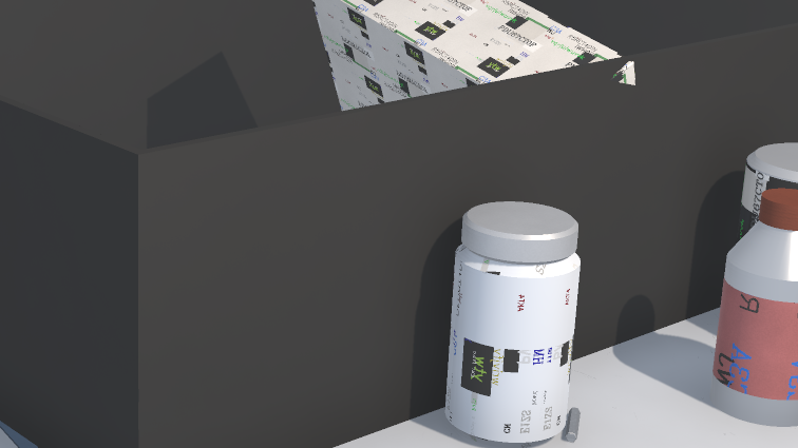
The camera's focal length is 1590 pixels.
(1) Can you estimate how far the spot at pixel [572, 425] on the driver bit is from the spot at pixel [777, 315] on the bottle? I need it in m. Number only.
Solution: 0.116
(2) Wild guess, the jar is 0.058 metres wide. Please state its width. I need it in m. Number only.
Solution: 0.059
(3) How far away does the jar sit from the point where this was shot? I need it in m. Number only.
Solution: 0.758
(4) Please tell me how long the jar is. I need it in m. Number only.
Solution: 0.121
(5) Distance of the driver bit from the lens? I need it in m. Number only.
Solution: 0.798
